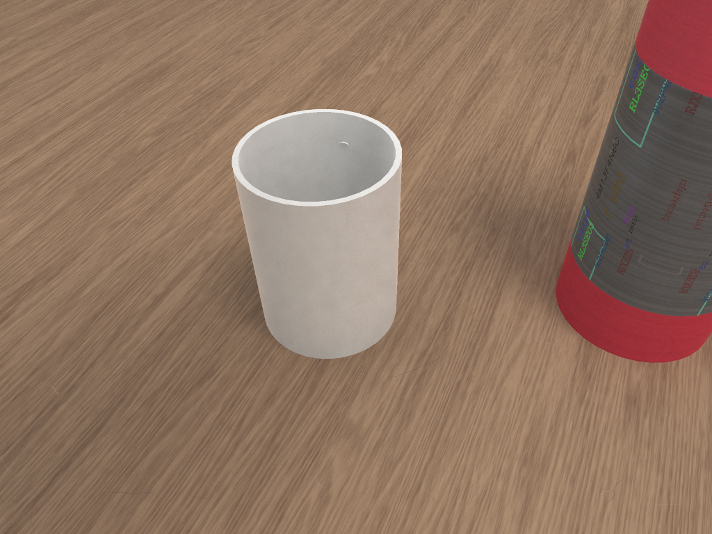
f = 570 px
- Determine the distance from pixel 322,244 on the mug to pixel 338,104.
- 297mm
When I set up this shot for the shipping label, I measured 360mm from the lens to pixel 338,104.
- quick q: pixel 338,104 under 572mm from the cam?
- yes
